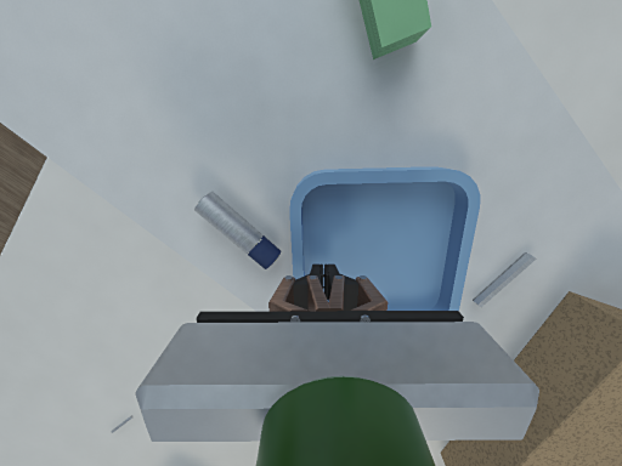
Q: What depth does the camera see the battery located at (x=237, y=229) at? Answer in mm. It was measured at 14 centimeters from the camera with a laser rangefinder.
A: 140 millimetres
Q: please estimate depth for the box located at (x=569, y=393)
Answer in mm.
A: 149 millimetres
